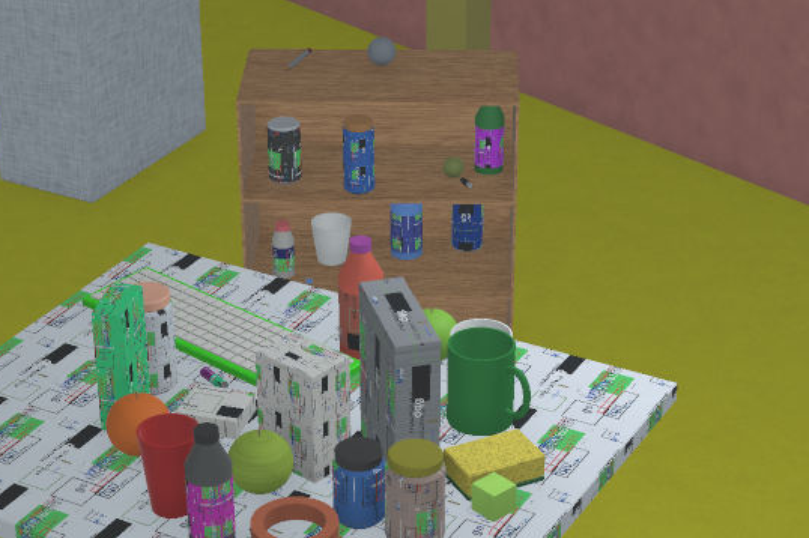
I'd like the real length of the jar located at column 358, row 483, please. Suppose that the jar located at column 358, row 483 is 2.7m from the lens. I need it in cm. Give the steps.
Distance ≈ 270.0 cm, as given
Endpoints: (358, 438), (358, 528)
Span in the image = 528 - 438 = 90 px
Focal length ≈ 2060 px
Real span = distance · span in the image / focal length = 270.0 · 90 / 2060 = 11.8 cm
